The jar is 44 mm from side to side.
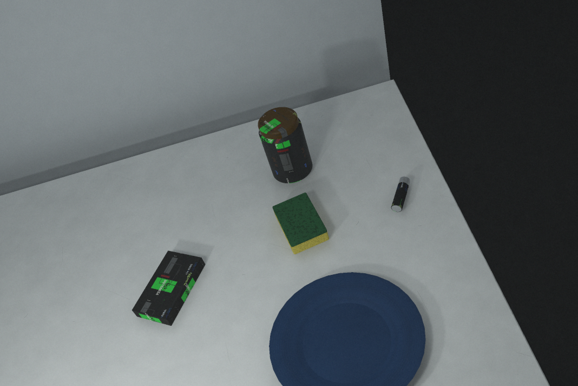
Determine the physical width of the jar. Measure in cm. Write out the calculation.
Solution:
Real size ≈ 4.4 cm (your figure)
There's nothing to calculate: the width is 4.4 cm.
